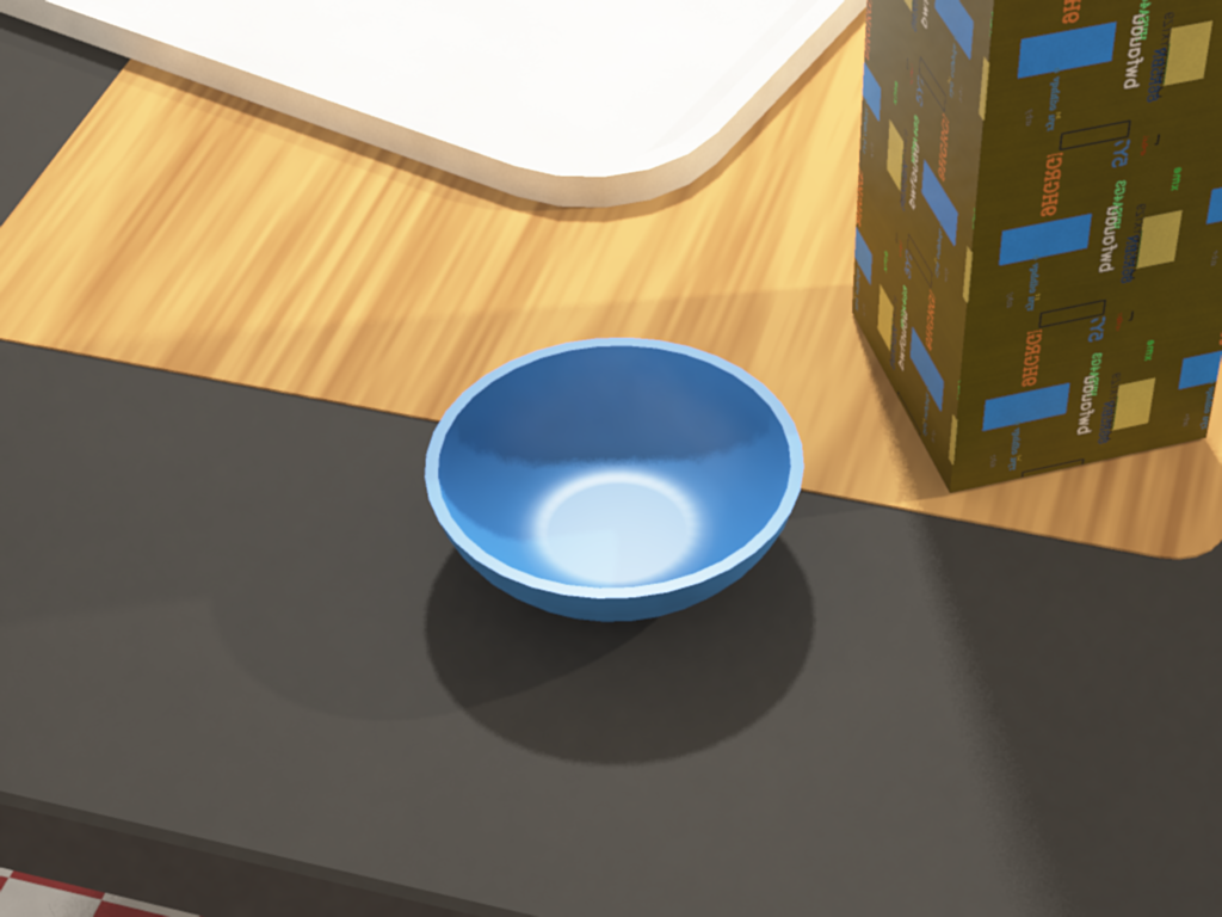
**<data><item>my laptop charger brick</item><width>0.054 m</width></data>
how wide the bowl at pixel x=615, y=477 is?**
Edge to edge, the bowl at pixel x=615, y=477 spans 0.088 m.

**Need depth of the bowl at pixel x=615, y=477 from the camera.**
The range from the camera to the bowl at pixel x=615, y=477 is 0.622 m.

